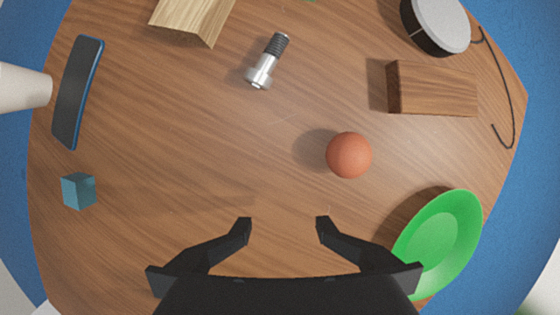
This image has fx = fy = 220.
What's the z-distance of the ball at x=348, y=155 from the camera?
Its depth is about 15.6 centimeters.
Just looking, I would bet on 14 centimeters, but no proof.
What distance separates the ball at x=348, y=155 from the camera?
15.6 centimeters, roughly.
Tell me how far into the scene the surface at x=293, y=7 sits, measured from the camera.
I'd estimate 17.2 centimeters.
